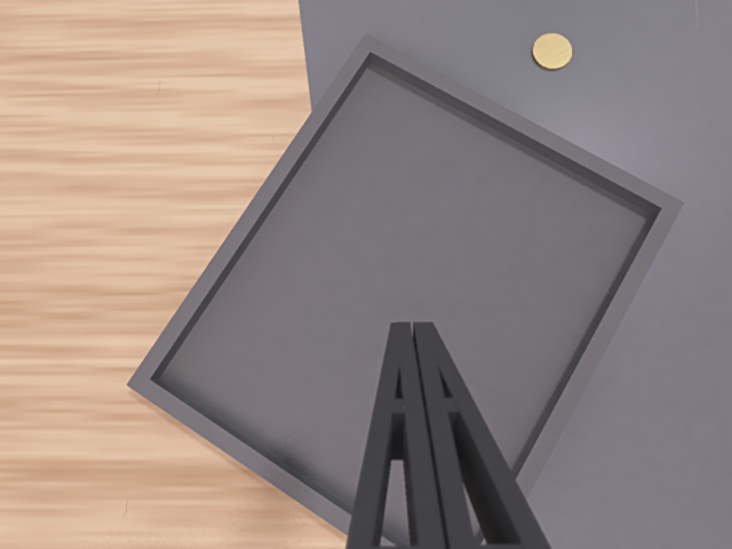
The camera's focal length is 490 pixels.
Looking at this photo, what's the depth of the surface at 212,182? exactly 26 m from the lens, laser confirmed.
It looks closer to 25.6 cm, so I'd double-check that 26 m.
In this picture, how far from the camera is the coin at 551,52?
26 cm
